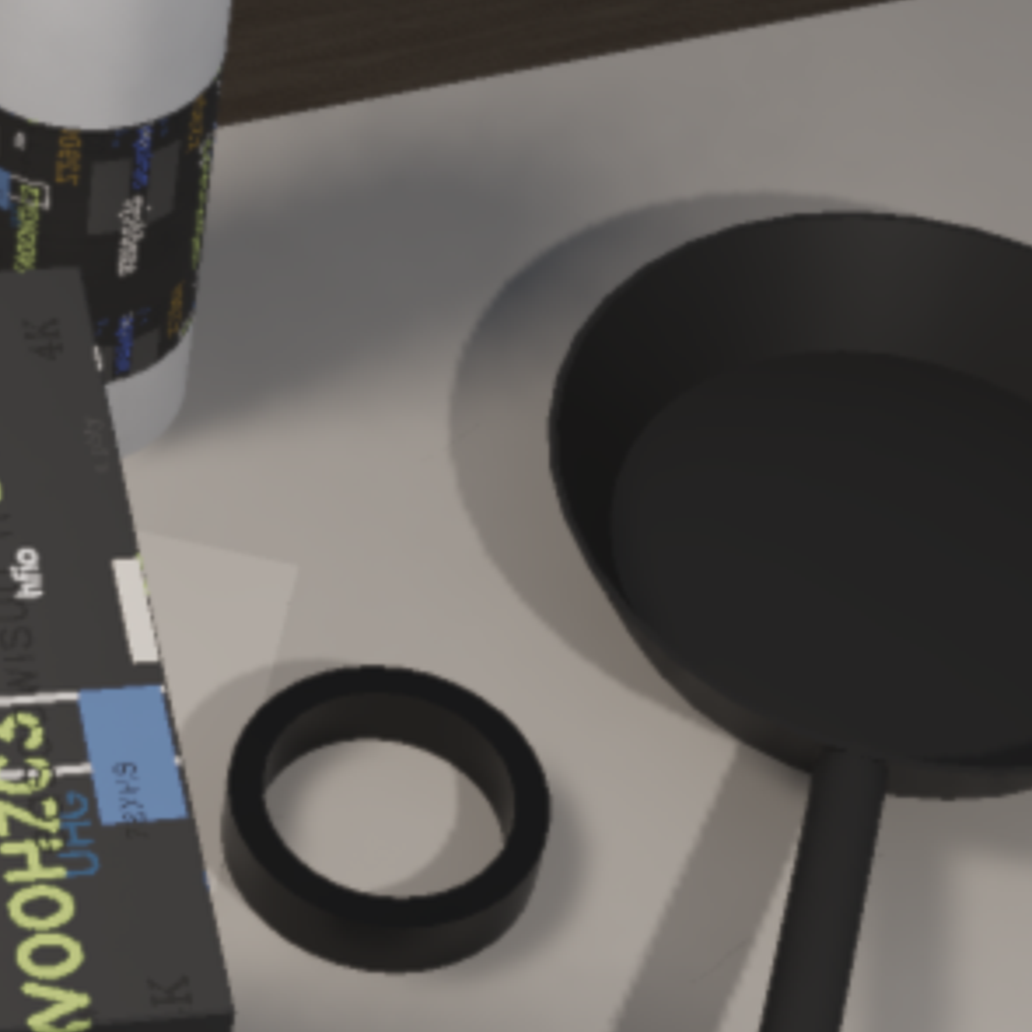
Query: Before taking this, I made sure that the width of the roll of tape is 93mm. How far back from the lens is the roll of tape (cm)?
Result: approx. 104.1cm
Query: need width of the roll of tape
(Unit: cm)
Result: 9.3cm
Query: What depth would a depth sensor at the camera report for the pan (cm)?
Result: approx. 116.9cm
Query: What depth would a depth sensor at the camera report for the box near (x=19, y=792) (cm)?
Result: approx. 74.5cm
